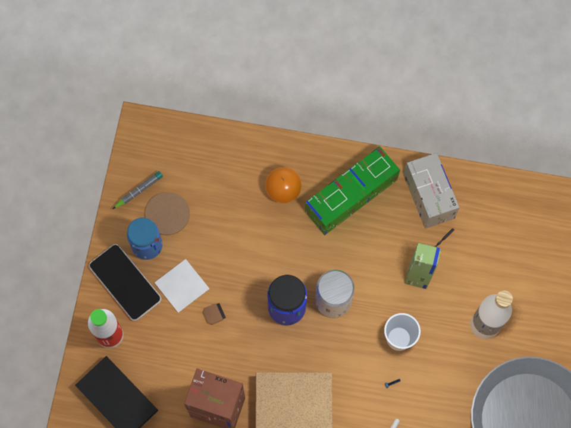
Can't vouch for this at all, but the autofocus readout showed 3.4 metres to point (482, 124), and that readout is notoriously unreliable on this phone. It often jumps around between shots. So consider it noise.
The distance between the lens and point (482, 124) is 3.5 metres.
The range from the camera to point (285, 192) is 2.6 metres.
